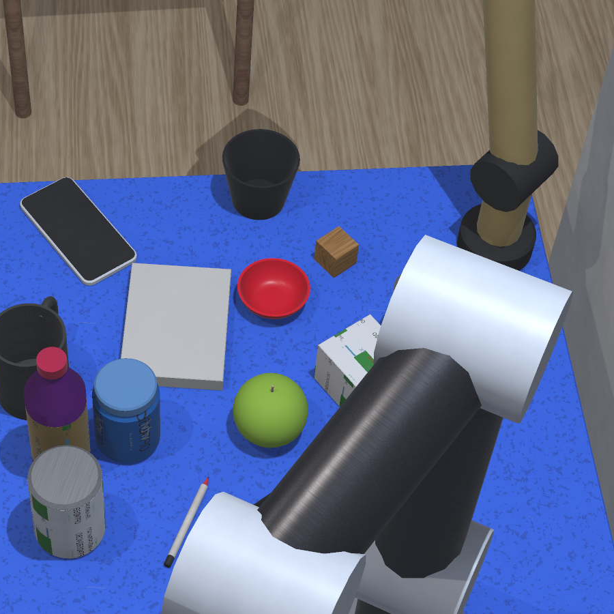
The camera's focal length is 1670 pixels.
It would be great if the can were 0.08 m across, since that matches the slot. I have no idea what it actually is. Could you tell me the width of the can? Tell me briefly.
It's about 0.07 m across.
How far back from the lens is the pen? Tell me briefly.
Around 1.73 m.
